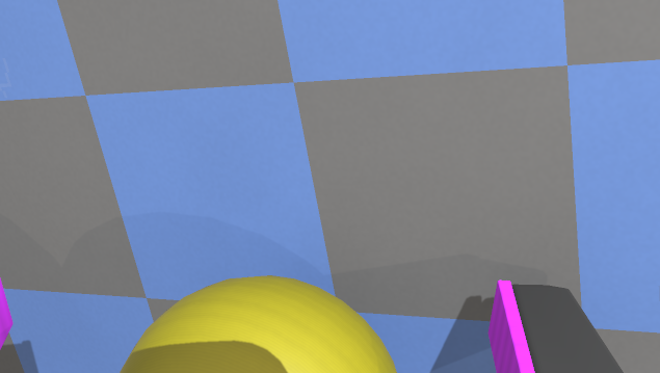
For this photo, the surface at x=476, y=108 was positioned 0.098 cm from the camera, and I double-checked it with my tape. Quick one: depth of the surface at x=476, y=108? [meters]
That 0.098 cm doesn't fit this picture. I'd estimate 0.098 metres.
